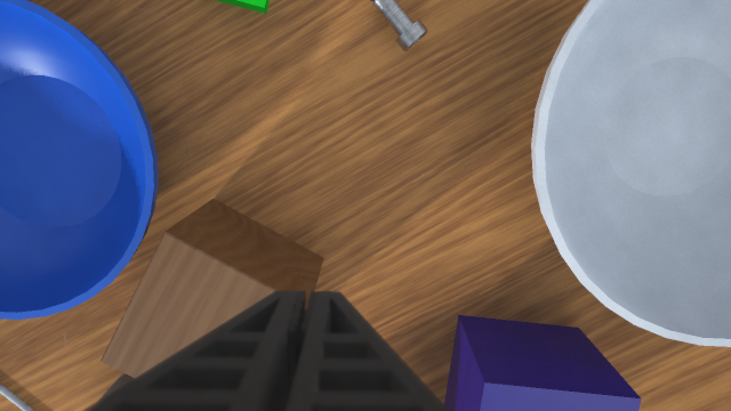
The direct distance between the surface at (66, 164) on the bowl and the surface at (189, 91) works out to 0.062 m.
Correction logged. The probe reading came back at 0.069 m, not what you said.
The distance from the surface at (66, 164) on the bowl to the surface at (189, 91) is 0.069 m.
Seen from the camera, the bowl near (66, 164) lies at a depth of 0.245 m.
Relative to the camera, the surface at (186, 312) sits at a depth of 0.199 m.
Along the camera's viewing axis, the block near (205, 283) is 0.196 m out.
